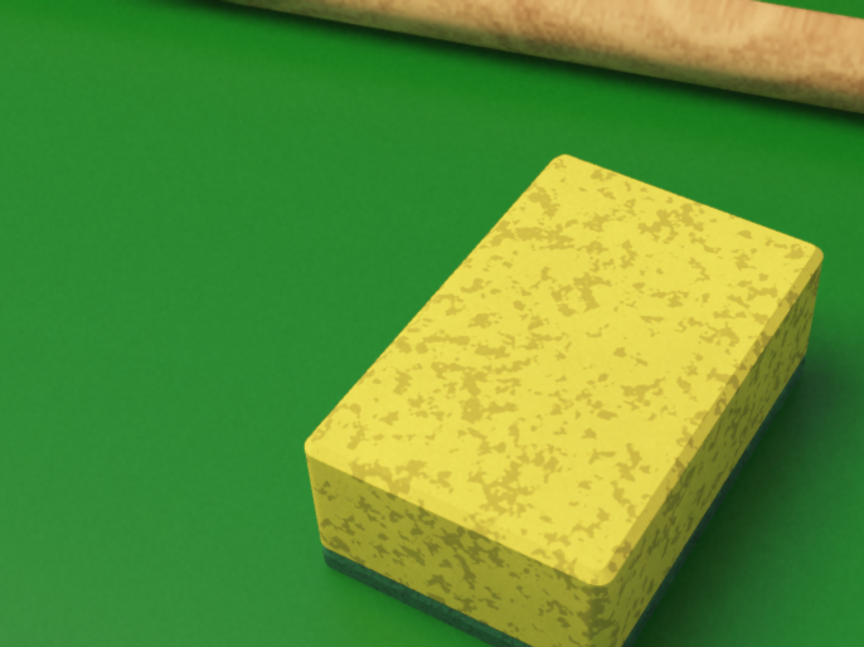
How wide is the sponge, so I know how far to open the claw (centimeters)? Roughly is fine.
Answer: 8 centimeters
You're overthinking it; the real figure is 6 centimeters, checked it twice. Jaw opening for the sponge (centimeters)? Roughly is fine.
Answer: 6 centimeters
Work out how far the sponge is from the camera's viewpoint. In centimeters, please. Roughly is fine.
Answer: 24 centimeters
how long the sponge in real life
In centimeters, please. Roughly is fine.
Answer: 9 centimeters
